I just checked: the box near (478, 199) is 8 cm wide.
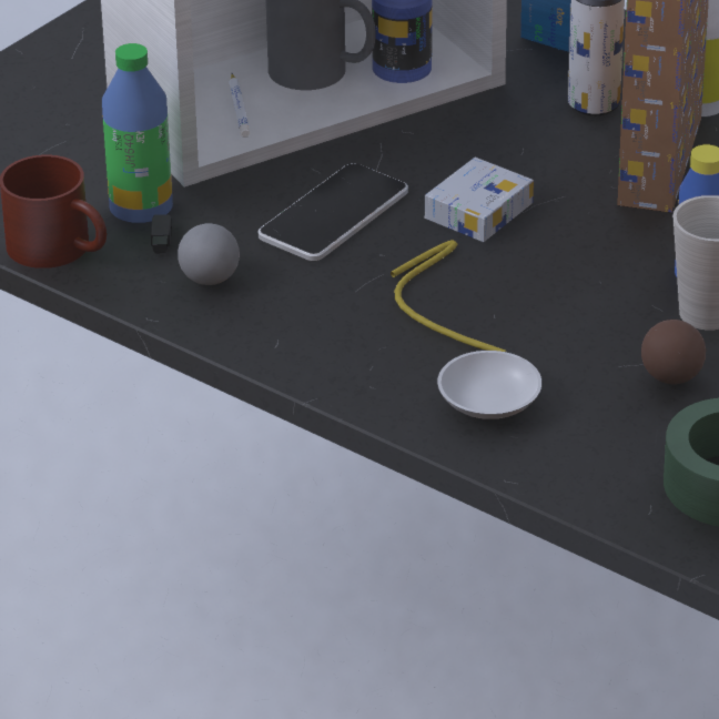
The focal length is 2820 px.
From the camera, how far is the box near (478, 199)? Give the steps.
Physical span = 8.0 cm (given)
Edges: (440, 184), (517, 214)
Apparent span = √((517 − 440)² + (214 − 184)²) = 83 px
Depth = focal length × physical span ÷ apparent span = 2820 × 8.0 ÷ 83 = 271.8 cm
